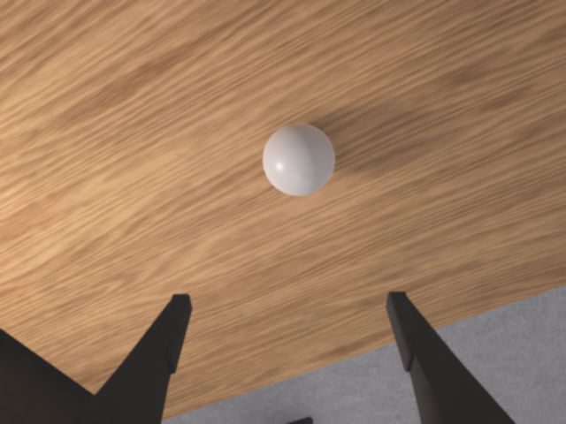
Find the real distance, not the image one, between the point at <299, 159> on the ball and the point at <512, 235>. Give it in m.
Around 0.295 m.
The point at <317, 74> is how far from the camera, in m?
Around 0.346 m.
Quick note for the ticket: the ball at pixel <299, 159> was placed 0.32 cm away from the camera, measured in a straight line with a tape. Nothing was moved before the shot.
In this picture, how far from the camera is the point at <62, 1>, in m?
Around 0.311 m.
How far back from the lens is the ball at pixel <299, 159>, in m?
0.32 cm can't be right. It looks like about 0.322 m.
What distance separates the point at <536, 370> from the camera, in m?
Around 1.743 m.
